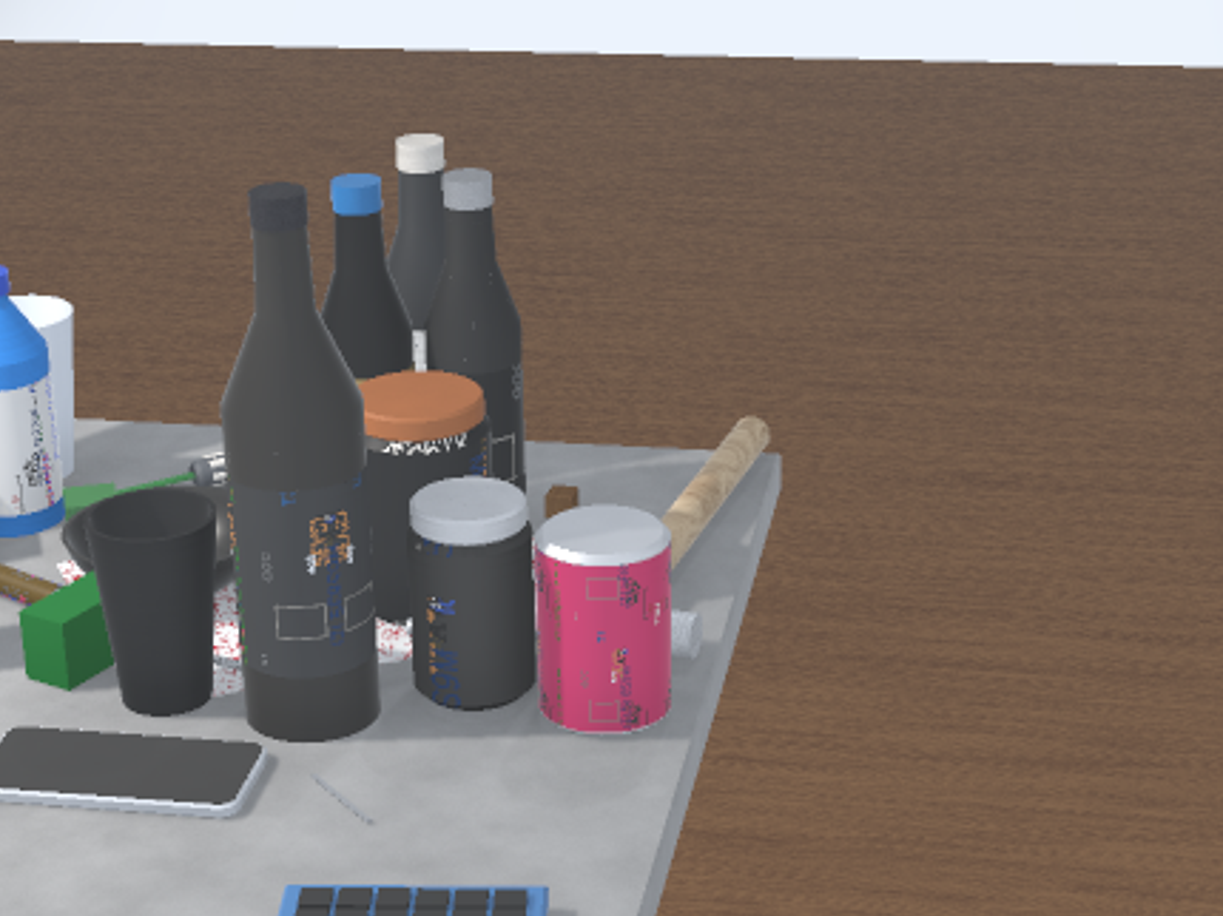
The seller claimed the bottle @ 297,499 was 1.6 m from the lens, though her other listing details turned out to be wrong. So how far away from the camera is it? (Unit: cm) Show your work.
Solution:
Actual span ≈ 7.4 cm
Edge pixels: (227, 467), (366, 457)
Span in pixels = √((366 - 227)² + (467 - 457)²) = 139 px
Focal length ≈ 2770 px
Distance = focal length × actual span / span in pixels = 2770 × 7.4 / 139 = 147.5 cm
